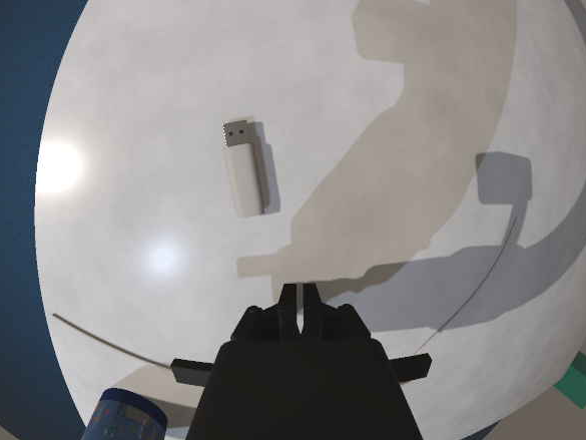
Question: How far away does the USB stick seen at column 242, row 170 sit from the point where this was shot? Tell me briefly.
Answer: Looks like 12.1 cm.

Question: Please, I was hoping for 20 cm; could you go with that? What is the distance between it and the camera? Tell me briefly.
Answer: I'd estimate 12.1 cm.

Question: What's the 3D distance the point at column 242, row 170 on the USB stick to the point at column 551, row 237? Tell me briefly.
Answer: Looks like 33.6 cm.

